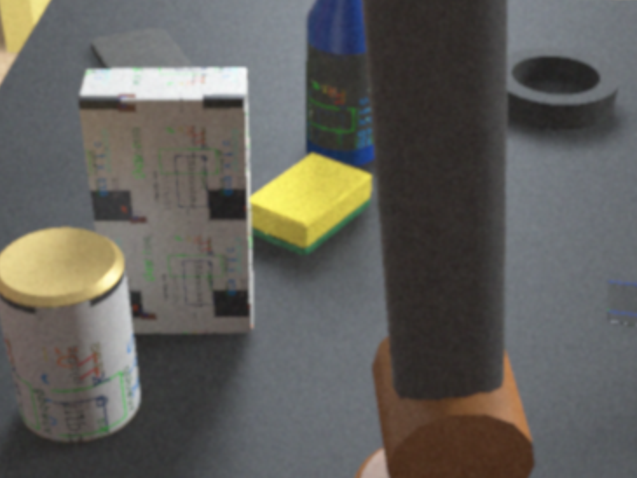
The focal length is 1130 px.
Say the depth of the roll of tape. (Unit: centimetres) roughly 101.4 centimeters
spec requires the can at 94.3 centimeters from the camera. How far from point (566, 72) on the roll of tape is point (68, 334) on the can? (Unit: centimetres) roughly 60.4 centimeters
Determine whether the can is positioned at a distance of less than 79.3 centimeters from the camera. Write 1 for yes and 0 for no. 1
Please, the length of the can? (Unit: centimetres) roughly 12.5 centimeters
